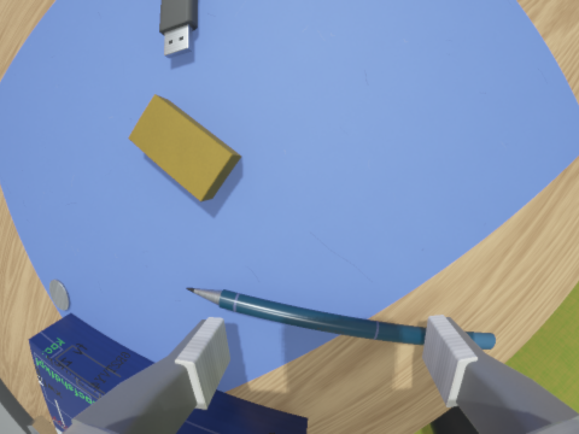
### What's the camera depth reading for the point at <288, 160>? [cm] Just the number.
11.2

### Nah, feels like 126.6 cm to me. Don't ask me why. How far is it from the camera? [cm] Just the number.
11.2

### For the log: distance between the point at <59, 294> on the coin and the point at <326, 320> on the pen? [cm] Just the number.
16

